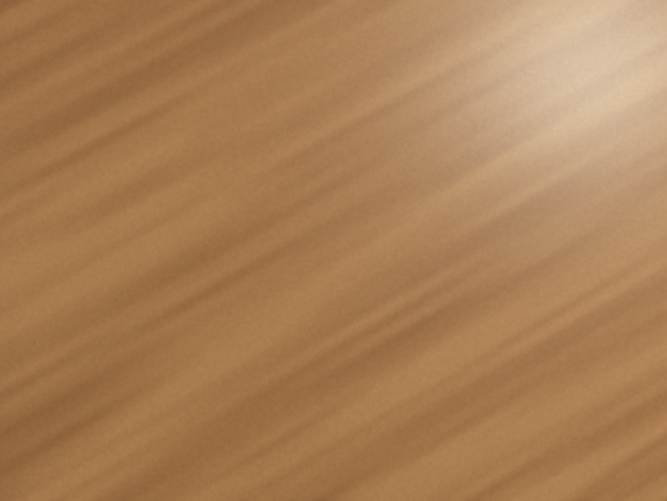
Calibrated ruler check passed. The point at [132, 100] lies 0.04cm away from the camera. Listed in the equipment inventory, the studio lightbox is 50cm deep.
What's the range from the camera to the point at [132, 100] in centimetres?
It looks closer to 9.7cm, so I'd double-check that 0.04cm.
